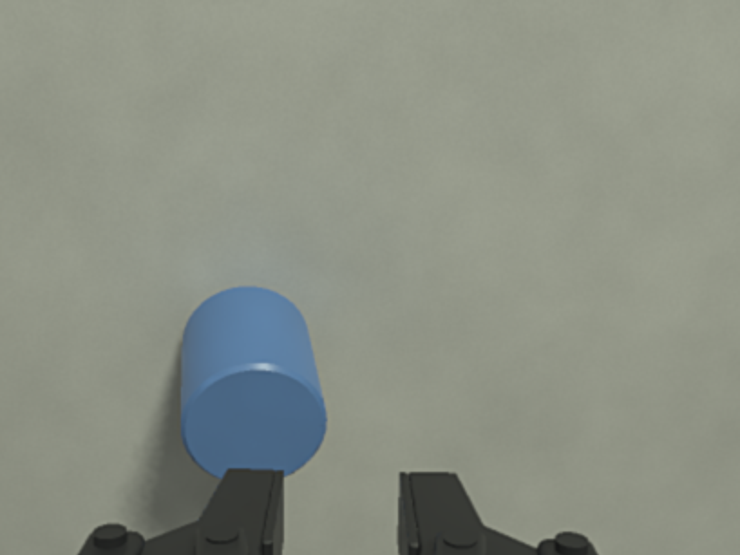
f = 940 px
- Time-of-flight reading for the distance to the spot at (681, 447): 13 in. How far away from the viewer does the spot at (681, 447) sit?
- The camera is separated from the spot at (681, 447) by 13 in.
